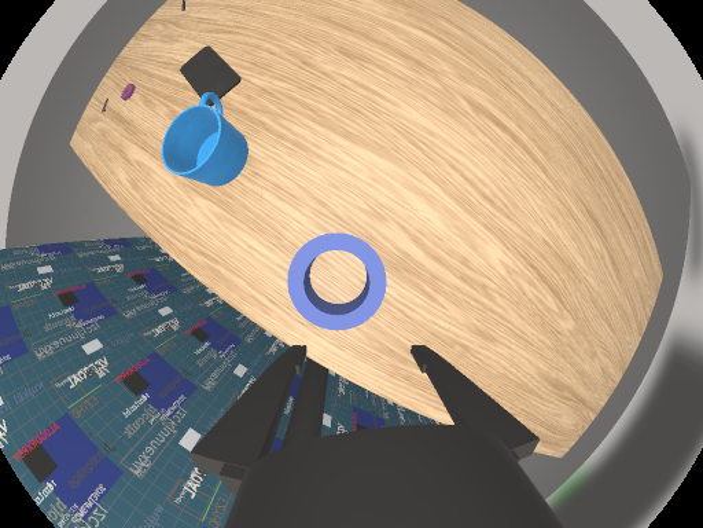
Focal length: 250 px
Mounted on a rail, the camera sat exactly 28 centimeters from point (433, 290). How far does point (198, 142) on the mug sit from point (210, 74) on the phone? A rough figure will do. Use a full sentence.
The vector from point (210, 74) on the phone to point (198, 142) on the mug has a length of 11 centimeters.
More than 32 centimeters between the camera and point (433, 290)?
nope
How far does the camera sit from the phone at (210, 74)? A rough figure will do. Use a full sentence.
The phone at (210, 74) has a depth from the camera of 23 centimeters.
